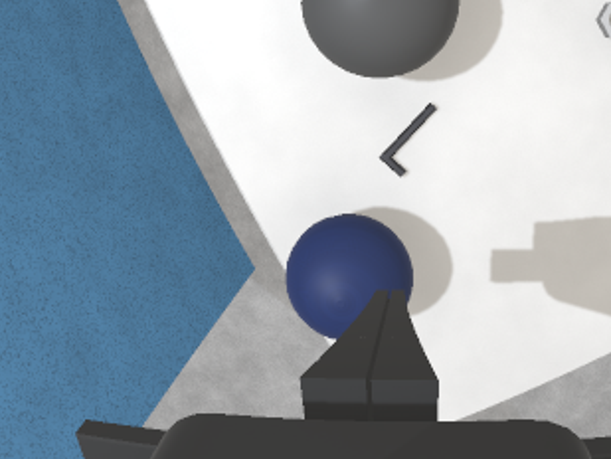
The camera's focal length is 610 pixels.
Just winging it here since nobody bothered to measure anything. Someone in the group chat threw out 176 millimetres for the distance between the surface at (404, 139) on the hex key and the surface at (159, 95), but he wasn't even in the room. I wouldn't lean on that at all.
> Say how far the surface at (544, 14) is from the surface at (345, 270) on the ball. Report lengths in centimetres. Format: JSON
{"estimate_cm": 14.4}
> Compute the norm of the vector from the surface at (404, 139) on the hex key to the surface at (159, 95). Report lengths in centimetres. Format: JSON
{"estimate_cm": 76.8}
